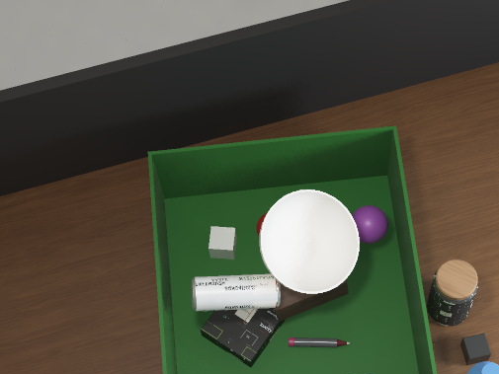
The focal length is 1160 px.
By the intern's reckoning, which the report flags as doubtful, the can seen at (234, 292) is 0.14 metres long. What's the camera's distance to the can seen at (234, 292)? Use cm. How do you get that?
True size ≈ 13.5 cm
Opposite edges: (191, 294), (279, 290)
Apparent size = sqrt((279 - 191)^2 + (294 - 290)^2) = 88 px
Depth = focal length * true size / apparent size = 1160 * 13.5 / 88 = 178.0 cm
